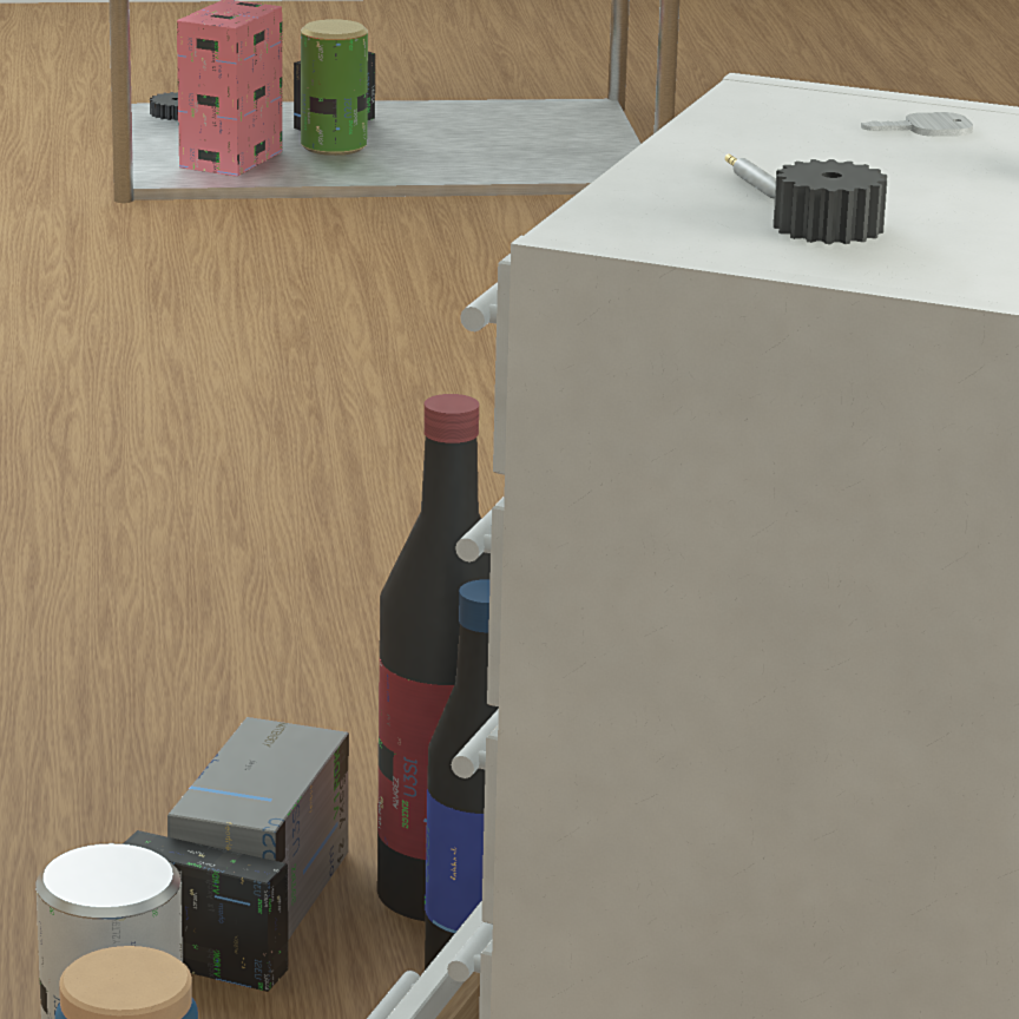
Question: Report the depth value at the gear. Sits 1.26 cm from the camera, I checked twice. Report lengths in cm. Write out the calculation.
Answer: 1.26 cm can't be right, so I'll go by the picture.
Actual size ~ 4.2 cm
Edges: (775, 197), (885, 205)
Size in pixels = sqrt((885 - 775)**2 + (205 - 197)**2) = 110 px
Focal length ~ 3220 px
Depth = focal length * actual size / size in pixels = 3220 * 4.2 / 110 = 122.9 cm
